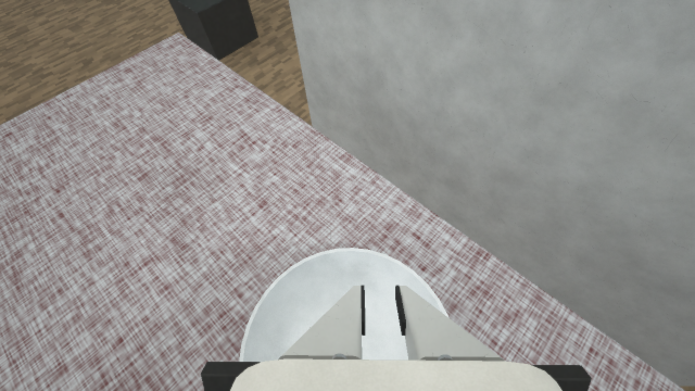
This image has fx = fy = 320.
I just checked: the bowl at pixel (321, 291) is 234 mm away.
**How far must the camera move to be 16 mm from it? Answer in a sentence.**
That comes to 218 mm.

